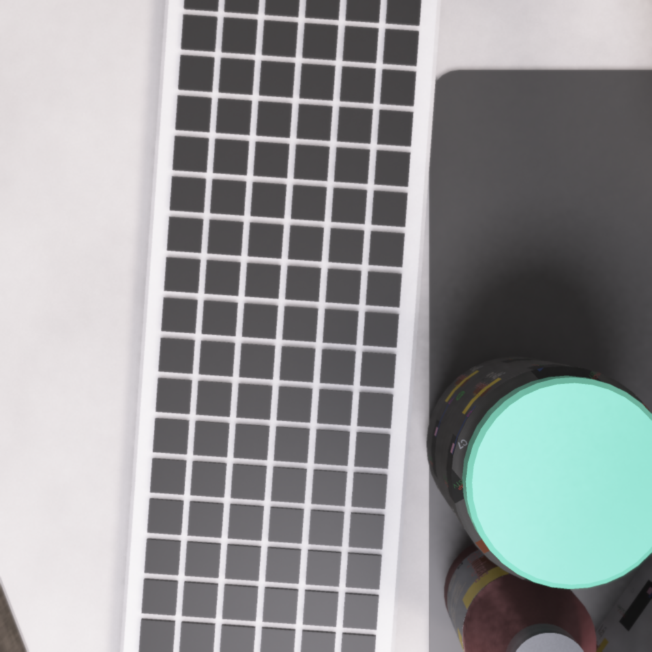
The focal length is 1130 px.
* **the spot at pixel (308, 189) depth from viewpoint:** 528 mm
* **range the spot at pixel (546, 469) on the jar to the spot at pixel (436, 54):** 220 mm
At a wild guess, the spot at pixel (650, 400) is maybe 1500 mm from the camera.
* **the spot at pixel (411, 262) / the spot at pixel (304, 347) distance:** 65 mm
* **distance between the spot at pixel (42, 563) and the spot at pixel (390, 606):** 170 mm
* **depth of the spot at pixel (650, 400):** 544 mm
